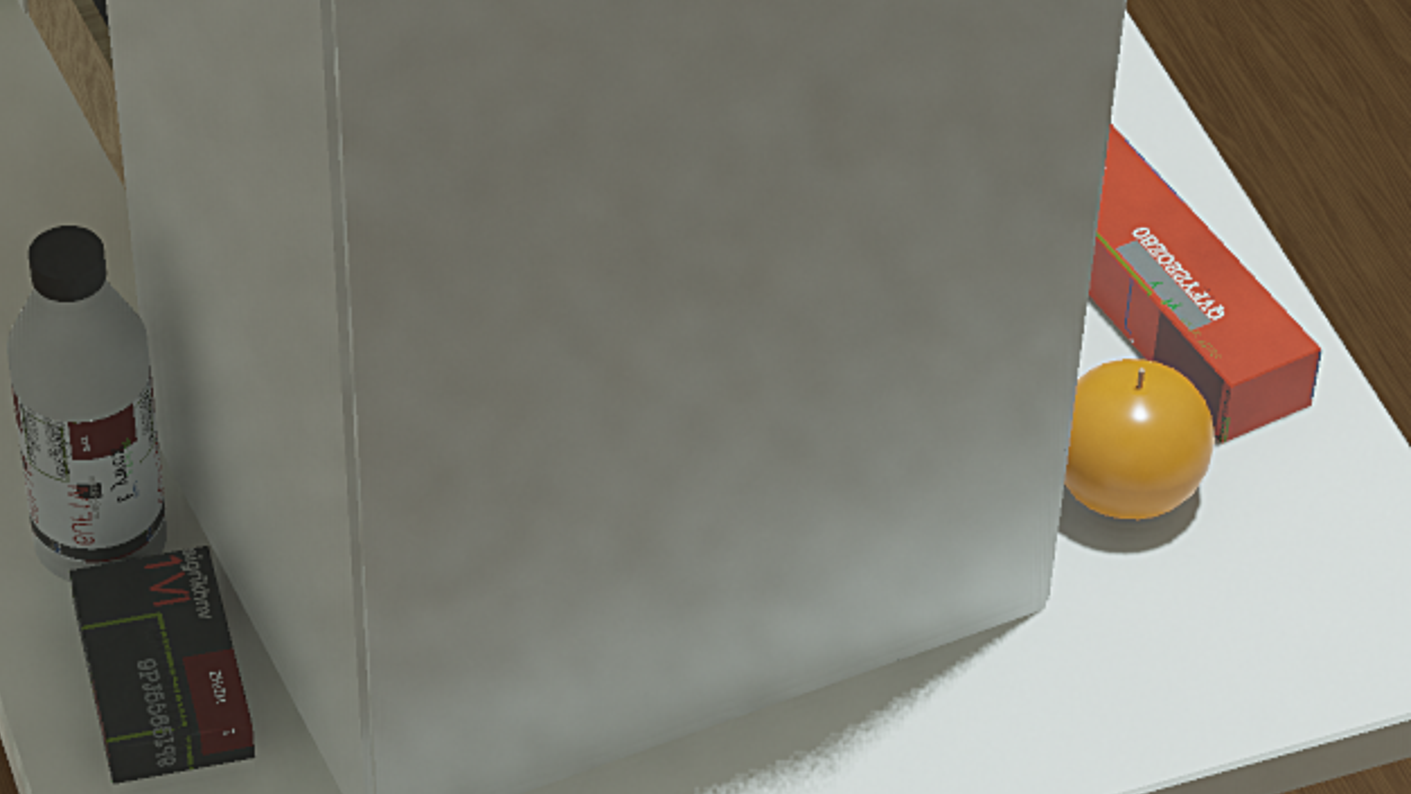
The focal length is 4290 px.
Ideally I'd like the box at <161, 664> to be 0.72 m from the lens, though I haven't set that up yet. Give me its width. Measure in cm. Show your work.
Distance ~ 173.7 cm
Edge pixels: (92, 679), (233, 648)
Size in pixels = sqrt((233 - 92)**2 + (679 - 648)**2) = 144 px
Actual size = distance * size in pixels / focal length = 173.7 * 144 / 4290 = 5.8 cm
